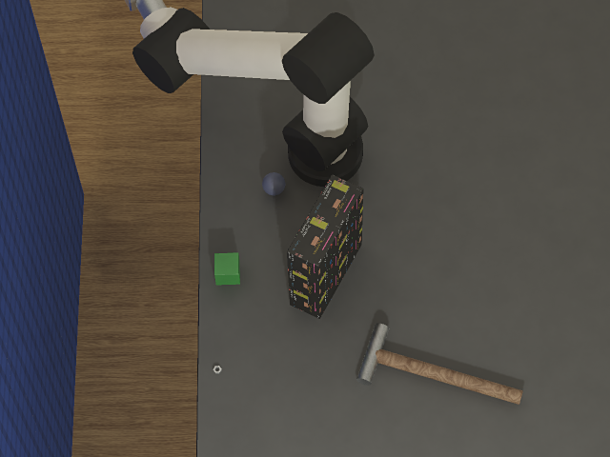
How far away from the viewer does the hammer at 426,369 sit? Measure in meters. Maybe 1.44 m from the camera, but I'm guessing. 2.99 m.
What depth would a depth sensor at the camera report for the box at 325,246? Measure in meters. 2.88 m.
